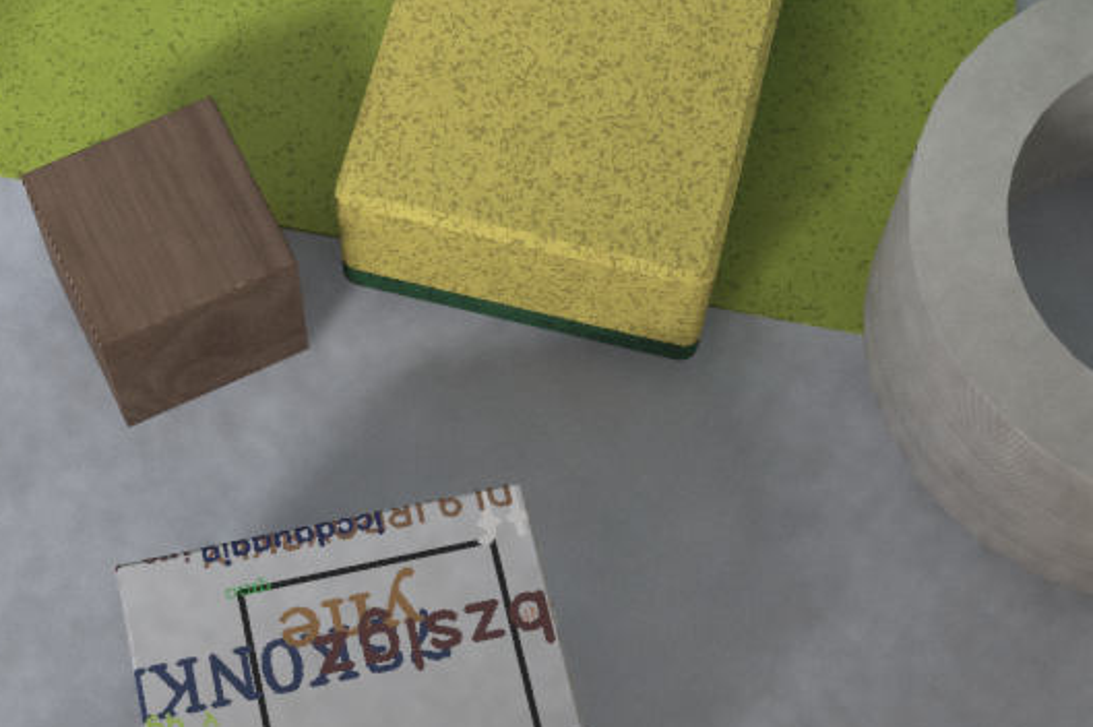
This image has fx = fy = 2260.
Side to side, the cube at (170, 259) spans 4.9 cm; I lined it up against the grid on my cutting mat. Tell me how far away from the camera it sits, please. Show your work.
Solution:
Physical span ≈ 4.9 cm (your figure)
Opposite edges: (71, 302), (272, 215)
Apparent span = √((272 - 71)² + (302 - 215)²) = 219 px
Depth = focal length × physical span / apparent span = 2260 × 4.9 / 219 = 50.6 cm
